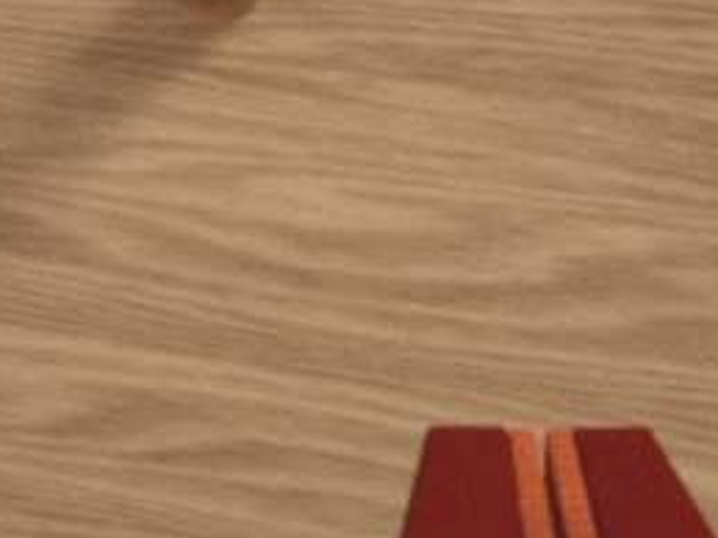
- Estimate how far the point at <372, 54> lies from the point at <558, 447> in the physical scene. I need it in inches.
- Approximately 6.4 inches.
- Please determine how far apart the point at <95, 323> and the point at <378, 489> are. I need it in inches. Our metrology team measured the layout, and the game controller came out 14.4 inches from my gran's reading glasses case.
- Approximately 2.7 inches.
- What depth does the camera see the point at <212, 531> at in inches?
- Approximately 9.8 inches.
